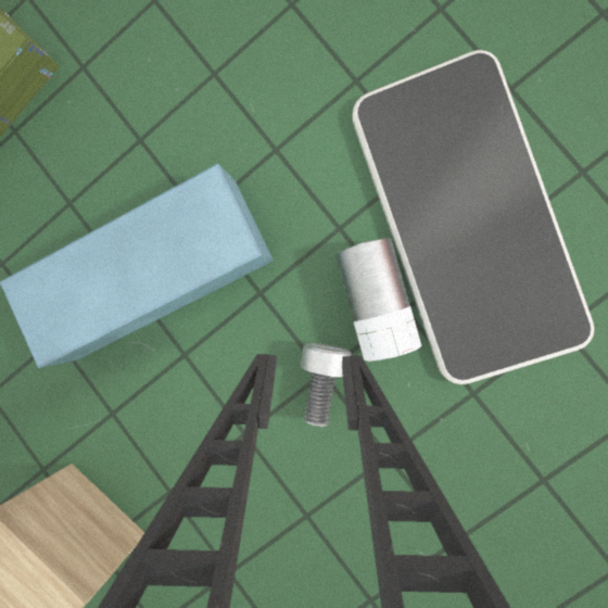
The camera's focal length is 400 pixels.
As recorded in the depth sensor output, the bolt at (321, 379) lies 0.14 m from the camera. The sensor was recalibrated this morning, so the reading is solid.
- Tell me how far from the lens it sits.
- 0.14 m
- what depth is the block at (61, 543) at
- 0.134 m
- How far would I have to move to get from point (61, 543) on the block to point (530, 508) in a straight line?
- 0.162 m
